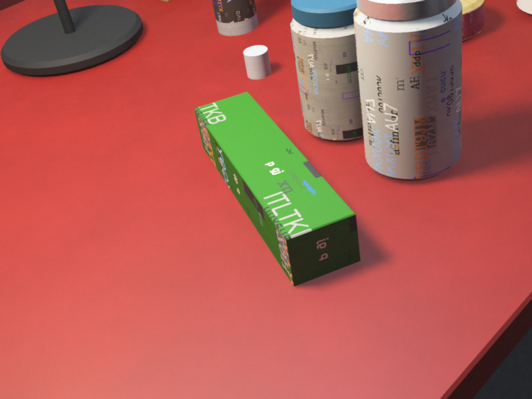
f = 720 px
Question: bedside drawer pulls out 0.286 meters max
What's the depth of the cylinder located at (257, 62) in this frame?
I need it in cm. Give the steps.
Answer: Actual size ≈ 2.3 cm
Endpoints: (245, 64), (269, 60)
Size in the image = sqrt((269 - 245)^2 + (64 - 60)^2) = 24 px
Distance = focal length * actual size / size in the image = 720 * 2.3 / 24 = 69.0 cm
